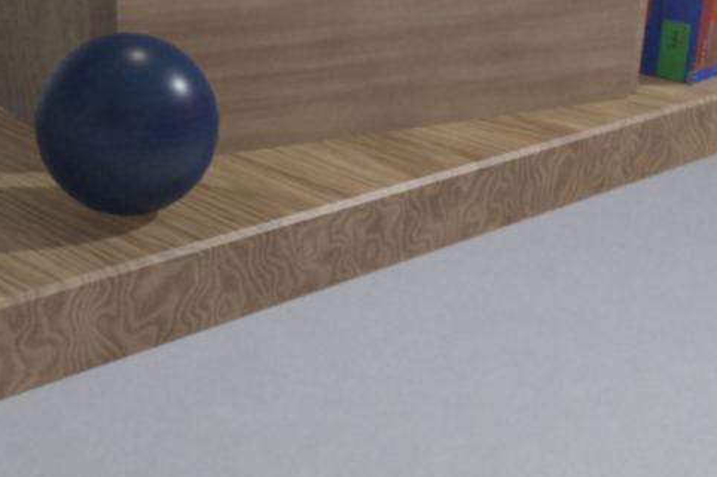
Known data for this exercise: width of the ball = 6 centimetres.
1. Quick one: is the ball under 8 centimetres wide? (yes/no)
Yes.
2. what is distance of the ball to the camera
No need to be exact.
42 centimetres.
